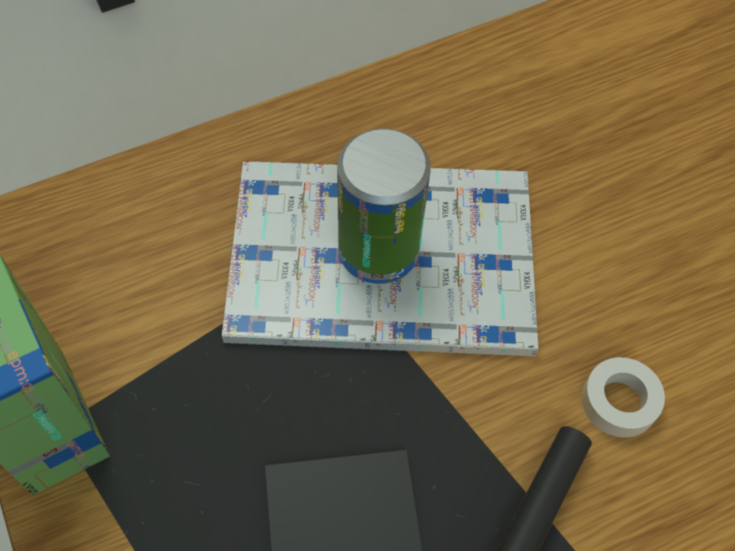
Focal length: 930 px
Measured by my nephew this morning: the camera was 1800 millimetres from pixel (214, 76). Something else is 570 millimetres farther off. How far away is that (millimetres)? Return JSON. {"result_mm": 2370}
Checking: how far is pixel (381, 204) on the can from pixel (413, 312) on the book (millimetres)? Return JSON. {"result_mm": 121}
